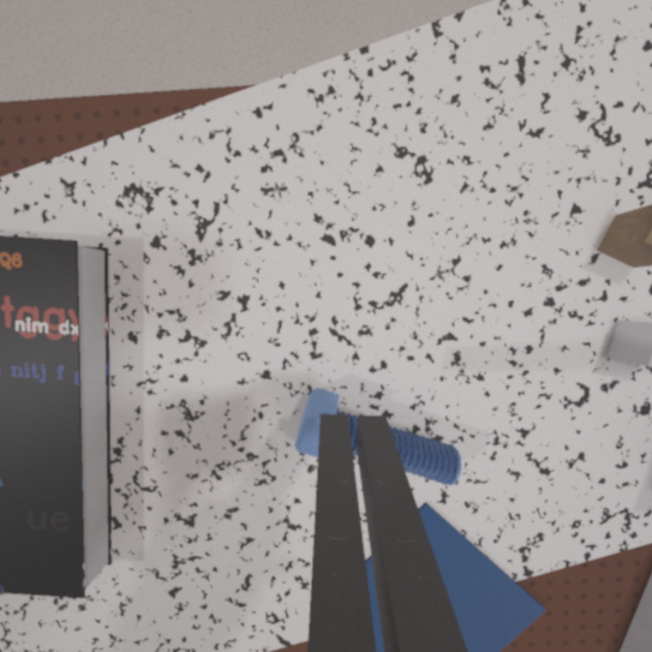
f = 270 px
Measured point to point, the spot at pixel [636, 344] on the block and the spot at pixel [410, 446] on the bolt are 12.8 cm apart.
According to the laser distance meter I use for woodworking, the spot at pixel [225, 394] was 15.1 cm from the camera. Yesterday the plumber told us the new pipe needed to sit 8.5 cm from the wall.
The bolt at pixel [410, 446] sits 13.2 cm from the camera.
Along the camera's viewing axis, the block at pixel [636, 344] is 13.6 cm out.
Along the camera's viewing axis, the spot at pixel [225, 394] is 15.1 cm out.
